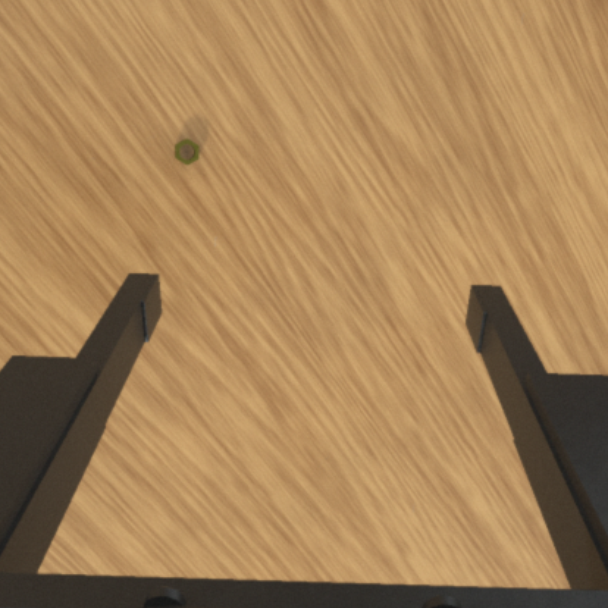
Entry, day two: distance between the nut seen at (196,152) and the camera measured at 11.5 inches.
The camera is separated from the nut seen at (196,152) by 11.5 inches.
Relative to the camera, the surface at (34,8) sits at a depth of 10.5 inches.
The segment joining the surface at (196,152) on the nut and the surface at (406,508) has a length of 9.1 inches.
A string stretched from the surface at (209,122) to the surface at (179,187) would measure 1.3 inches.
